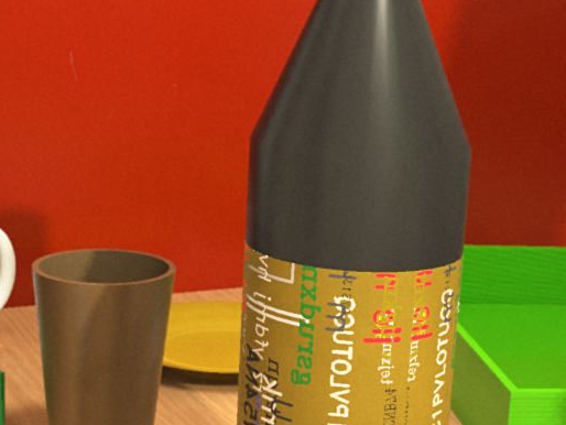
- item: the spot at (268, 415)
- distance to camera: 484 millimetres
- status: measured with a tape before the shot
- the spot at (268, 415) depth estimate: 484 millimetres
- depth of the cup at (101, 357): 657 millimetres
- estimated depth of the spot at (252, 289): 486 millimetres
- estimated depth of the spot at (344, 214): 453 millimetres
